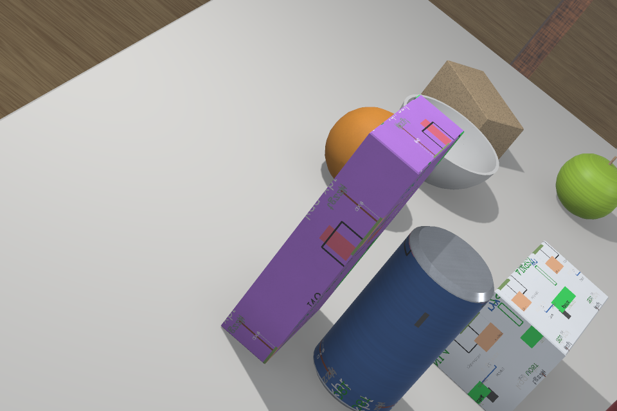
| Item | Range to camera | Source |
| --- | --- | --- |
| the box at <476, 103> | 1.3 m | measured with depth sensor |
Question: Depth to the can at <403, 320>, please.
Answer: ~0.864 m

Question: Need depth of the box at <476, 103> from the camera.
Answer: 1.3 m

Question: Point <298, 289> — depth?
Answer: ~0.862 m

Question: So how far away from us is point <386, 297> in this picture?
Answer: ~0.869 m

